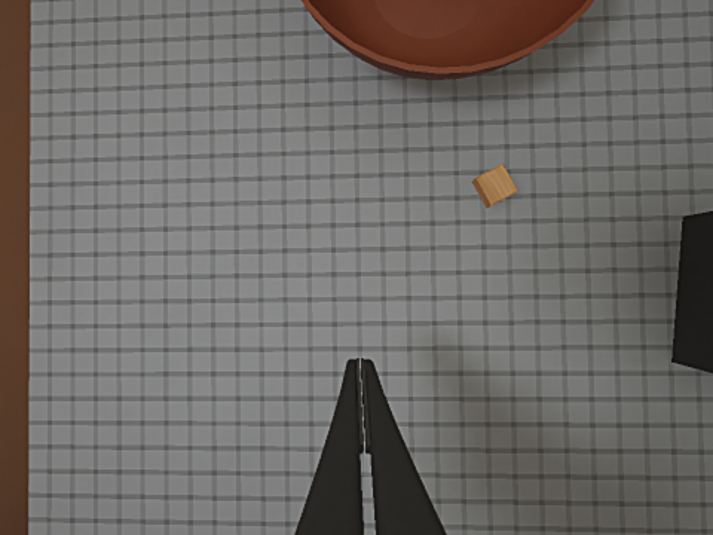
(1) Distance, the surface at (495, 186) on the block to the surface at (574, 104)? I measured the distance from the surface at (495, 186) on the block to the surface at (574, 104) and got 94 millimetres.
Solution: Between the surface at (495, 186) on the block and the surface at (574, 104), the distance is 94 millimetres.
